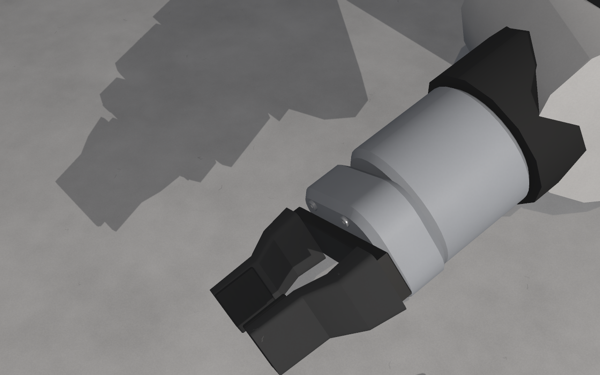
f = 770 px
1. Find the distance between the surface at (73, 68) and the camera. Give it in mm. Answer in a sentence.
The surface at (73, 68) is at a depth of 644 millimeters.
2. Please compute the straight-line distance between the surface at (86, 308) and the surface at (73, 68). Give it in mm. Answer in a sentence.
The Euclidean distance from the surface at (86, 308) to the surface at (73, 68) measures 254 millimeters.
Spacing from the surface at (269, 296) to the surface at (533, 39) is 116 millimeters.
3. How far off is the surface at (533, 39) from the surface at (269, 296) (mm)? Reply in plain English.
Straight-line distance, the surface at (269, 296) to the surface at (533, 39): 116 millimeters.
